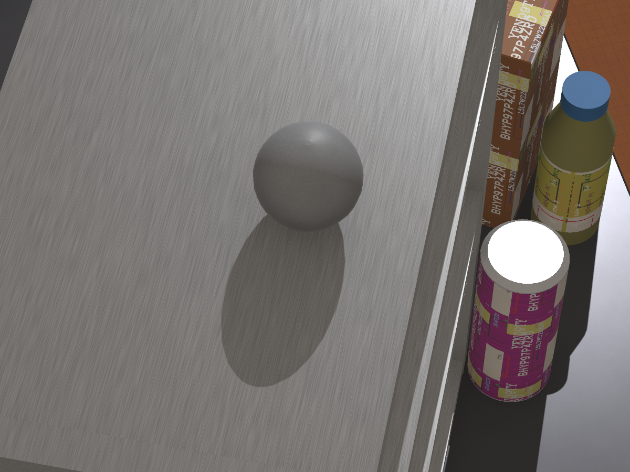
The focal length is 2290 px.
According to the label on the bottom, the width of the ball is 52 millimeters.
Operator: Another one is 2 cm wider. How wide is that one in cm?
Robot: 7.2 cm.
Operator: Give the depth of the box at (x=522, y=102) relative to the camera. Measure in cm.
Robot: ~187.3 cm.
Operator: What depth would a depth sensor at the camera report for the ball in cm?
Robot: ~106.8 cm.
